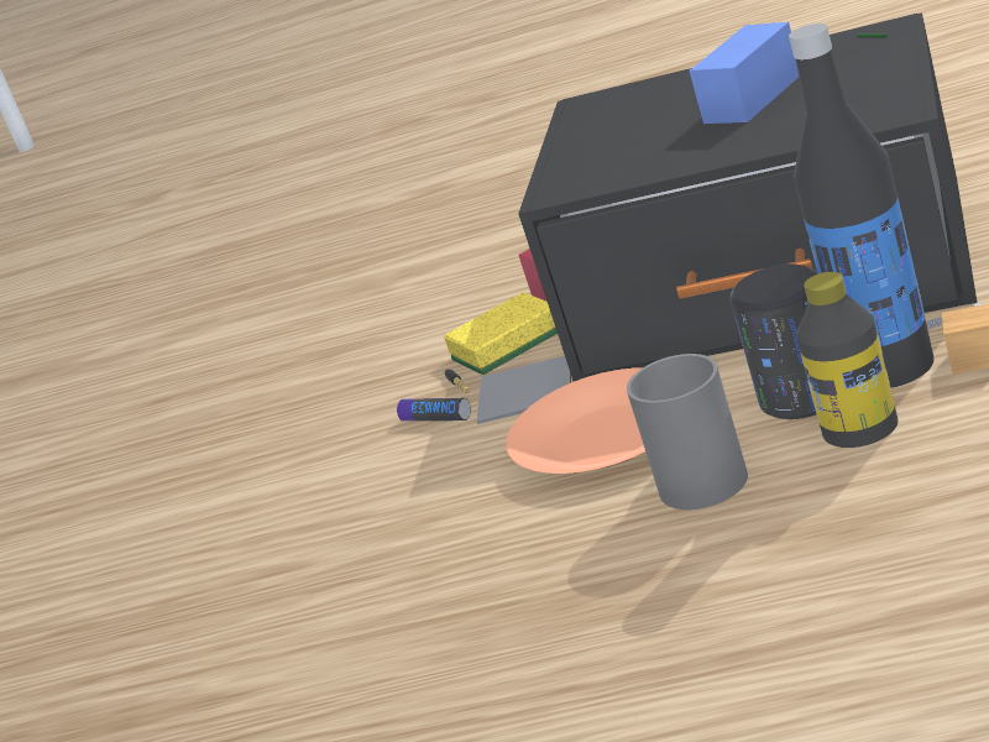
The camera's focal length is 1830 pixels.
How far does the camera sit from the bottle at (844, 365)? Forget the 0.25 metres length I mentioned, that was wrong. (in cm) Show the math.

Physical size ≈ 14.0 cm
Endpoints: (821, 273), (864, 444)
Apparent size = sqrt((864 - 821)^2 + (444 - 273)^2) = 176 px
Distance = focal length * physical size / apparent size = 1830 * 14.0 / 176 = 145.6 cm
